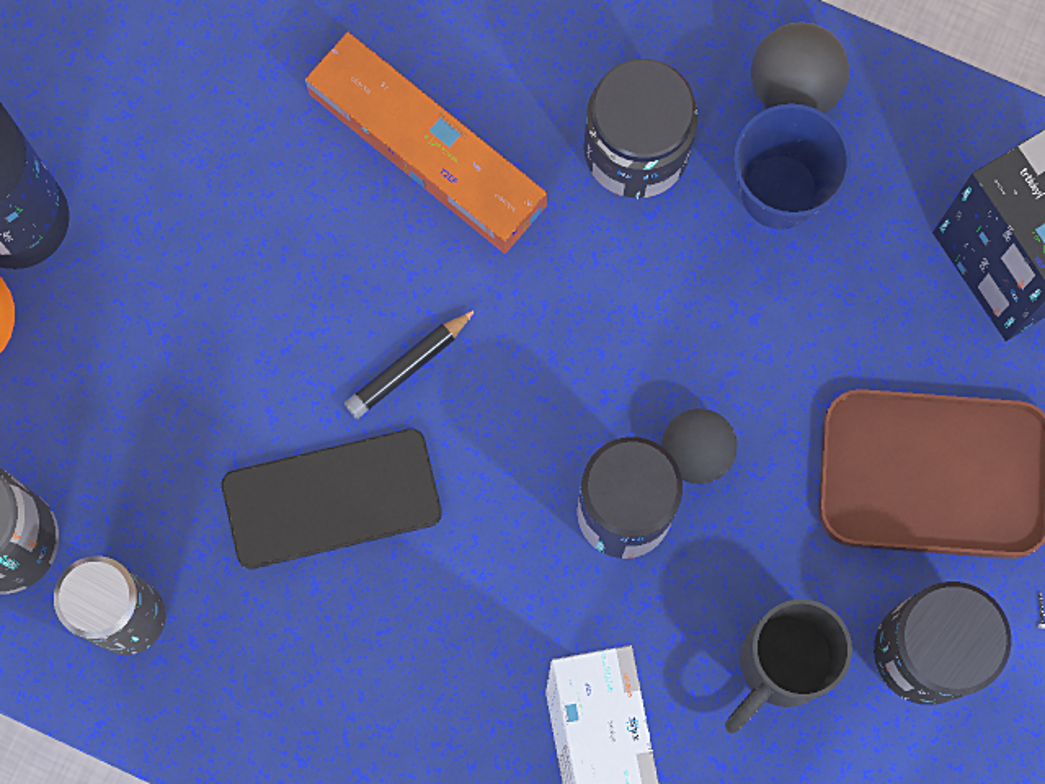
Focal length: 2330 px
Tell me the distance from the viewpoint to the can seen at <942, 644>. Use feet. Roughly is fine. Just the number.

5

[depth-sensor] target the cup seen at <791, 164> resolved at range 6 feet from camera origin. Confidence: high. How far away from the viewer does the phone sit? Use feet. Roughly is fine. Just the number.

6

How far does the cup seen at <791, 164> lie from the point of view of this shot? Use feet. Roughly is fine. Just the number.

6

